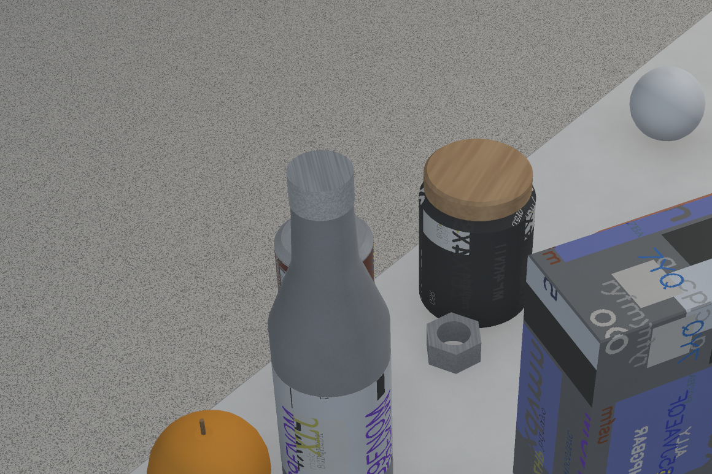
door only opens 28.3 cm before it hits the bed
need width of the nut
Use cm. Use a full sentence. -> The nut has a width of 3.3 cm.
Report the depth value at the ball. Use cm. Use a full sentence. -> The ball has a depth from the camera of 97 cm.
